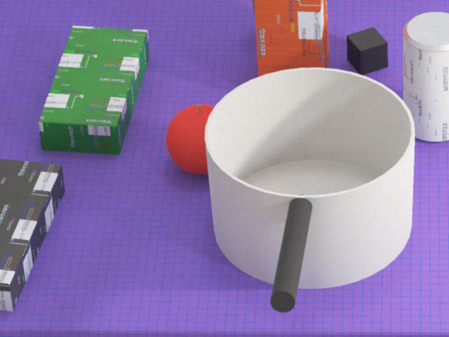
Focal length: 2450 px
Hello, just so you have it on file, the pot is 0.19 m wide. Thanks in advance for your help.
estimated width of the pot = 0.19 m
